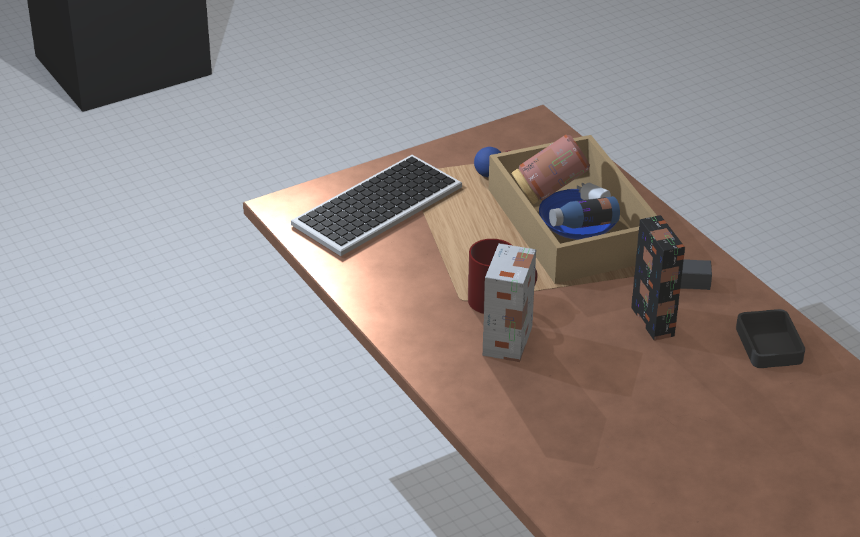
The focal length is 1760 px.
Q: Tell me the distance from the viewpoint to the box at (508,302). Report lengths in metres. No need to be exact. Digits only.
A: 2.8
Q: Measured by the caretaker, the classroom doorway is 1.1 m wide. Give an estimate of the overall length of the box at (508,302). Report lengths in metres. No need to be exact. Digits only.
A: 0.2
